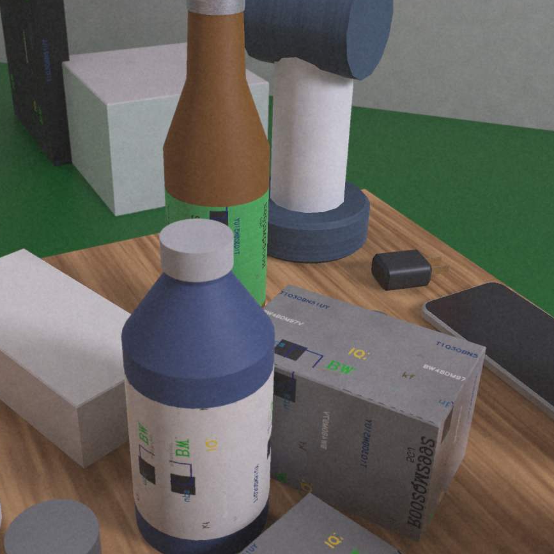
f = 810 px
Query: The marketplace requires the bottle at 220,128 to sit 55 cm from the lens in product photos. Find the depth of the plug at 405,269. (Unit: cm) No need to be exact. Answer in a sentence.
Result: Seen from the camera, the plug at 405,269 lies at a depth of 58 cm.
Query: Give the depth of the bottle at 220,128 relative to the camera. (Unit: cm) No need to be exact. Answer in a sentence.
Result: The z-distance from the camera to the bottle at 220,128 is 42 cm.
